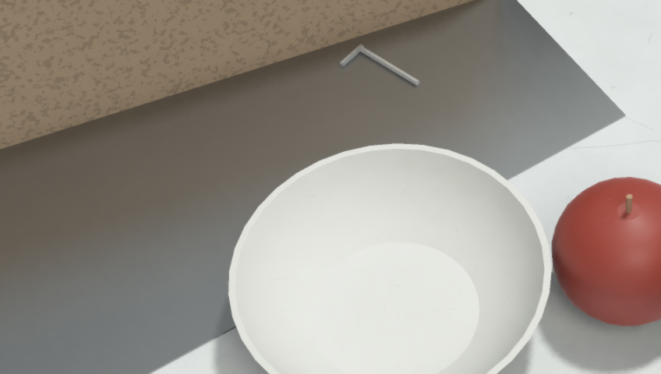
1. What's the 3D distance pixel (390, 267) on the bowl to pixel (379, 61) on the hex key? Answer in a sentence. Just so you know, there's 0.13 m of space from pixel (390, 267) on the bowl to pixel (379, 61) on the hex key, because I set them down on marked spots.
The vector from pixel (390, 267) on the bowl to pixel (379, 61) on the hex key has a length of 0.13 m.
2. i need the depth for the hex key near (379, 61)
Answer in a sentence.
The distance between the lens and the hex key near (379, 61) is 0.811 m.
